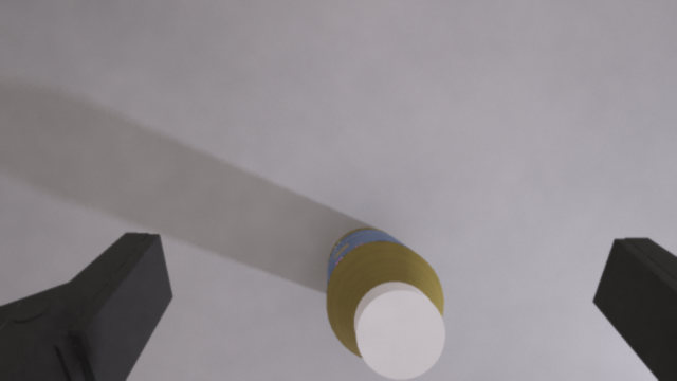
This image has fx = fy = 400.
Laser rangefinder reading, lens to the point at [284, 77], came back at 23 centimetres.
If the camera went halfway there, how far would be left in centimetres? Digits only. 11.5
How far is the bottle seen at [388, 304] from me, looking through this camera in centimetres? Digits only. 11.8
